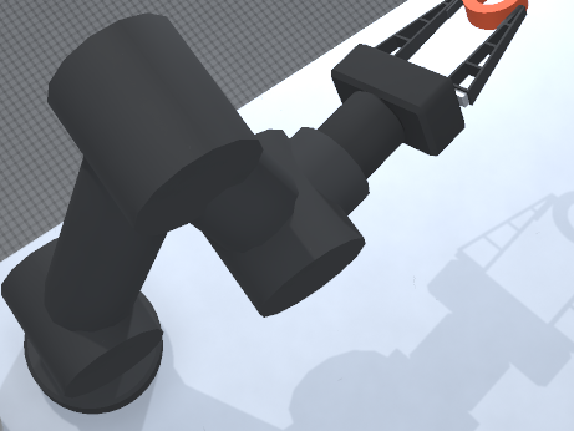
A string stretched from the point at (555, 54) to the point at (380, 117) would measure 44 centimeters.
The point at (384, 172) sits 114 centimeters from the camera.
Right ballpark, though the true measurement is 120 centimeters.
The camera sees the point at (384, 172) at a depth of 120 centimeters.
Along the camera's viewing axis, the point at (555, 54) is 127 centimeters out.
